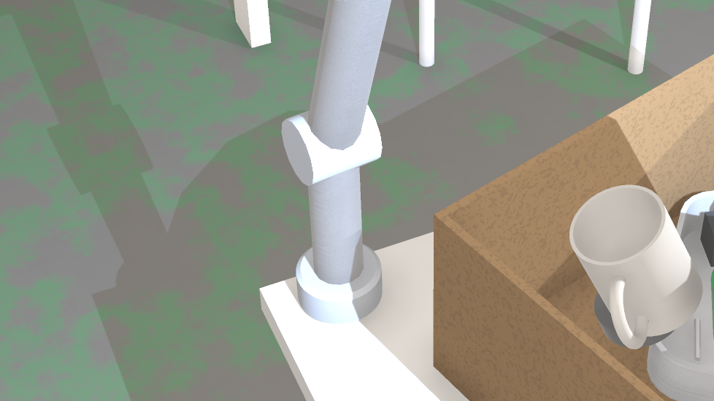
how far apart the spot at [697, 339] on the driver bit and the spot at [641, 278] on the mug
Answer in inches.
5.7
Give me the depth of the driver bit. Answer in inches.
45.8
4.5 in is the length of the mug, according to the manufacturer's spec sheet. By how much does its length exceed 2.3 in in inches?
2.2
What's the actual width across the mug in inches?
2.8
